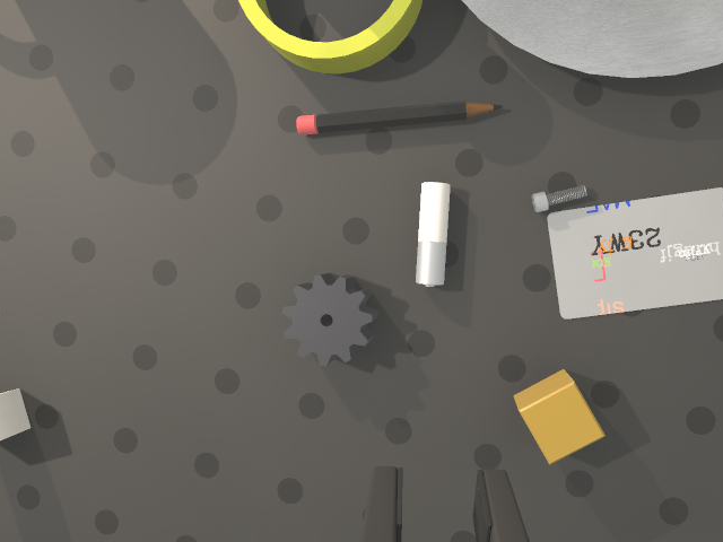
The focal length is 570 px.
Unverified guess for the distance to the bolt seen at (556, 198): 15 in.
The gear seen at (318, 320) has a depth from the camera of 11 in.
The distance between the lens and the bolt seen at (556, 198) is 10.7 in.
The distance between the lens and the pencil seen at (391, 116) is 11.1 in.
